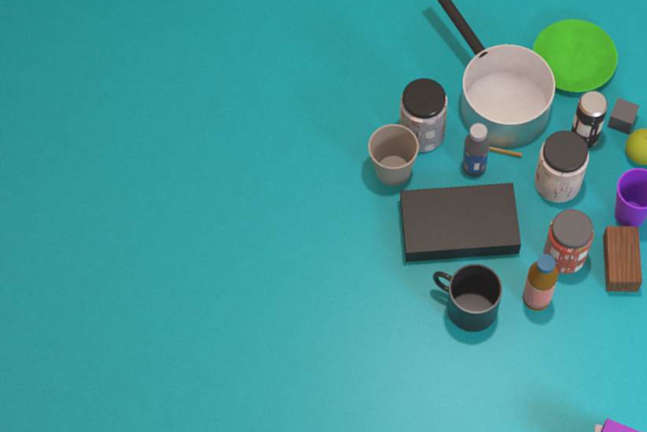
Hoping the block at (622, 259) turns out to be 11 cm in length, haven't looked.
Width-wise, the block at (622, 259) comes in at 6 cm.
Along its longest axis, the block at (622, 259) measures 12 cm.
